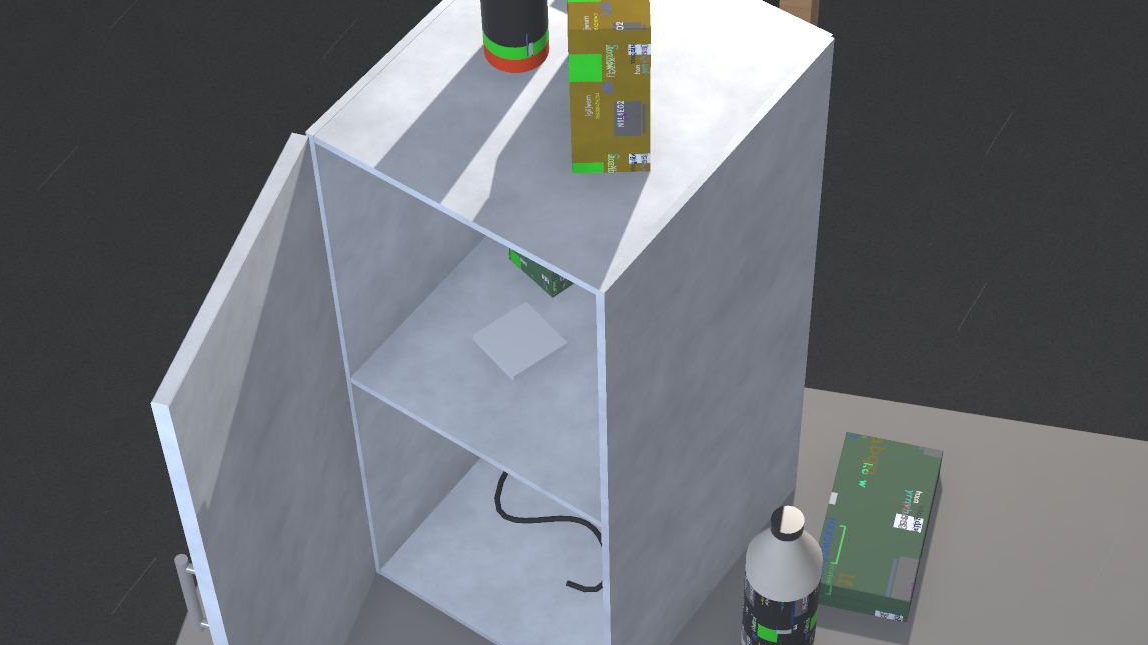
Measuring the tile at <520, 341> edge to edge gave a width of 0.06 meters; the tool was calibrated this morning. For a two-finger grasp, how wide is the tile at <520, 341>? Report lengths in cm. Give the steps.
Physical size = 6.0 cm (from the question)
Answer: 6.0 cm
